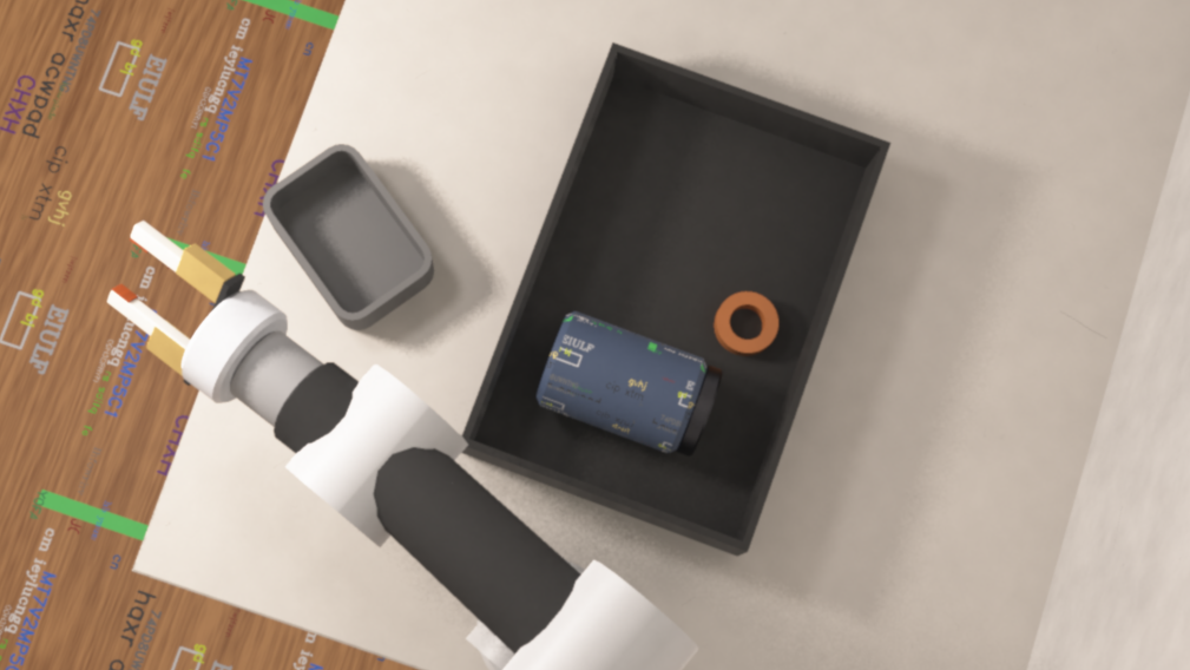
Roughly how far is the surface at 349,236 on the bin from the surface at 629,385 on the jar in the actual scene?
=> Between the surface at 349,236 on the bin and the surface at 629,385 on the jar, the distance is 1 foot.
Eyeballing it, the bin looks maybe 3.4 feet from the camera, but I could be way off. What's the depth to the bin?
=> The bin sits 5.5 feet from the camera.
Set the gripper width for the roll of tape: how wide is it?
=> The roll of tape has a width of 0.2 feet.
